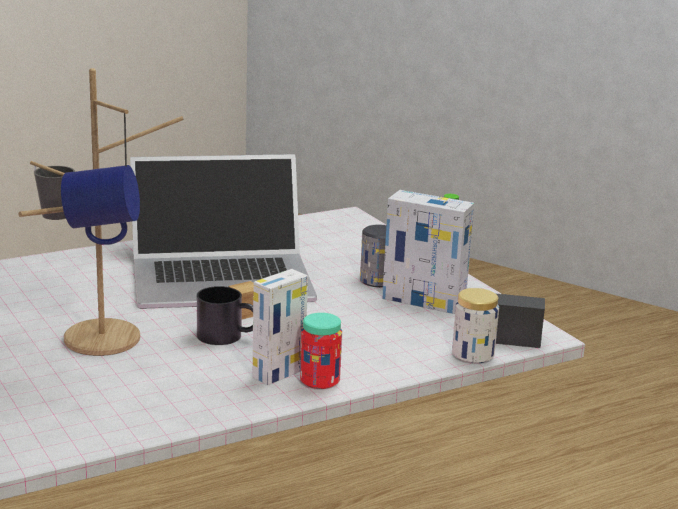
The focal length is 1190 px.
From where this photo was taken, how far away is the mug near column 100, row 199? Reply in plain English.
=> I'd estimate 1.86 m.
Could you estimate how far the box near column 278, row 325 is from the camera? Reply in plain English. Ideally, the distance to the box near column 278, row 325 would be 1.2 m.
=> I'd estimate 1.95 m.
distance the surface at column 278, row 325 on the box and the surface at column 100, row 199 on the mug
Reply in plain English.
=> That's roughly 0.35 m.
